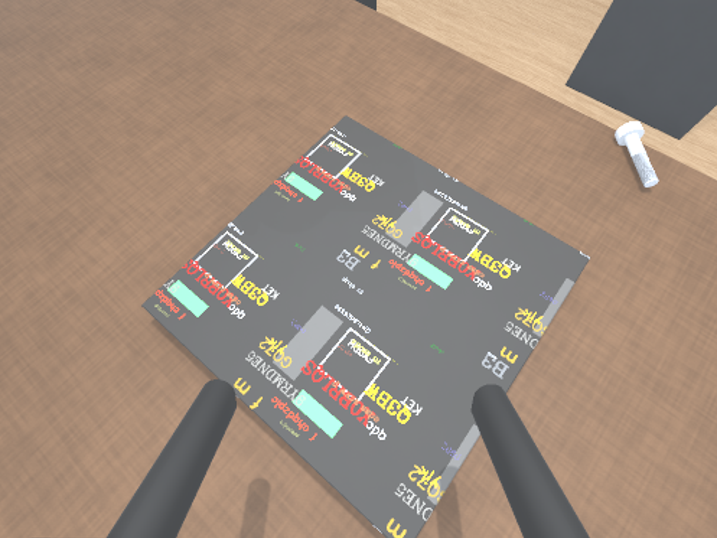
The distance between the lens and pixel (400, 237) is 10.2 inches.
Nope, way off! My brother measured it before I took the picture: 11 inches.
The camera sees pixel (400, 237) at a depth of 11 inches.
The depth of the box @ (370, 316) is 9.9 inches.
